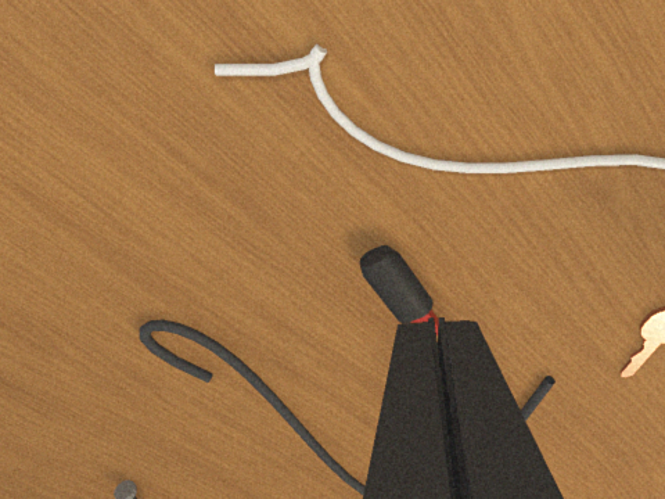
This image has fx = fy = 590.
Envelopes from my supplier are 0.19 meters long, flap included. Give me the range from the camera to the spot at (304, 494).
roughly 0.404 meters
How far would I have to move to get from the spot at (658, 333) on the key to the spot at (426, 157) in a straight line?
roughly 0.15 meters
